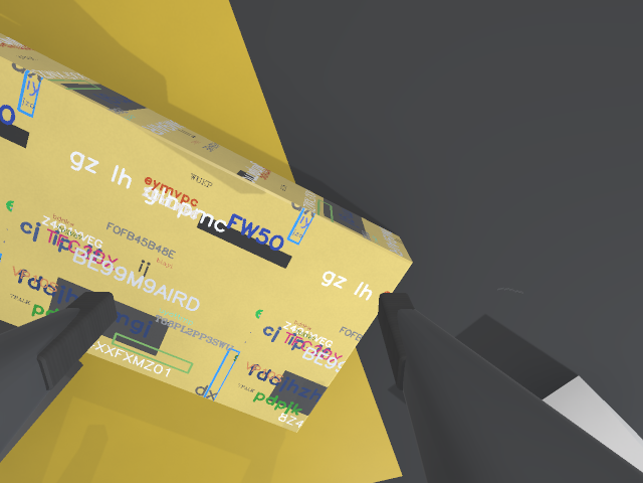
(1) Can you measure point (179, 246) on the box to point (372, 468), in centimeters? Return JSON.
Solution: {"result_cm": 17}
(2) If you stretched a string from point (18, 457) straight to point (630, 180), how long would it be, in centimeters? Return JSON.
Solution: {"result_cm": 33}
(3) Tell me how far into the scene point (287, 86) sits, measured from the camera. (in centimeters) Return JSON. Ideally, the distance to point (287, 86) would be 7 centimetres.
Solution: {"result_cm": 14}
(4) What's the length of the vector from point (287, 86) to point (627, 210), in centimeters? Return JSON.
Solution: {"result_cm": 15}
